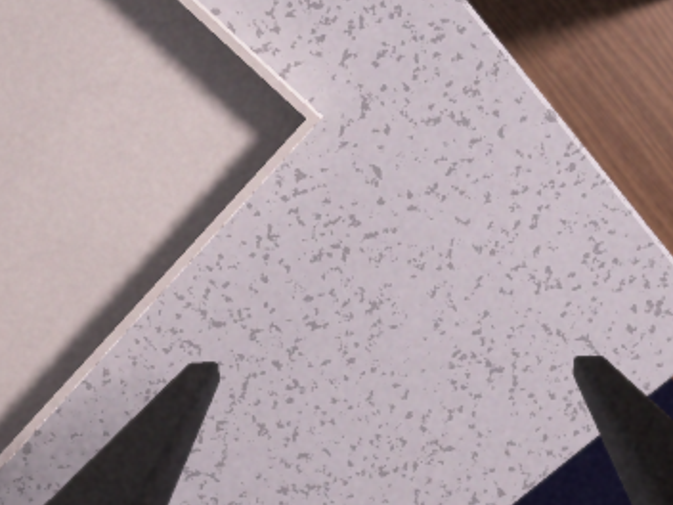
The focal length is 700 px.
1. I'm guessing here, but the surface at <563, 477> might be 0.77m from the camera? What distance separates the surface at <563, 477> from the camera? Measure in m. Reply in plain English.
Depth: 0.727m.
